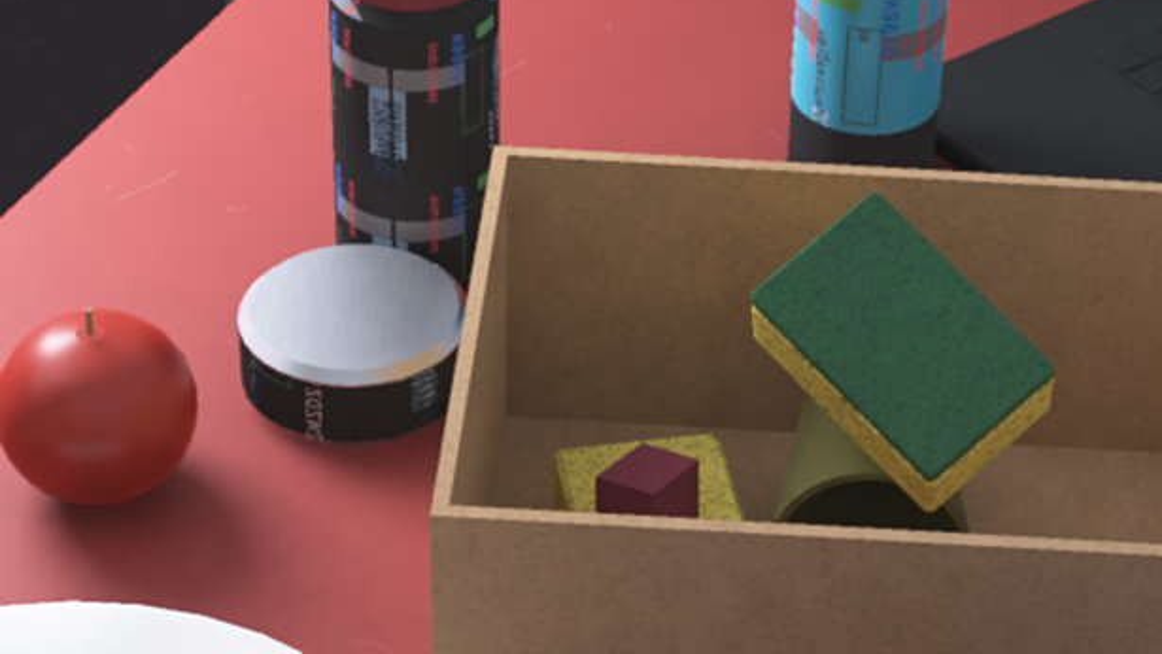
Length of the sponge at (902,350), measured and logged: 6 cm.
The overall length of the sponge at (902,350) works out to 6 cm.
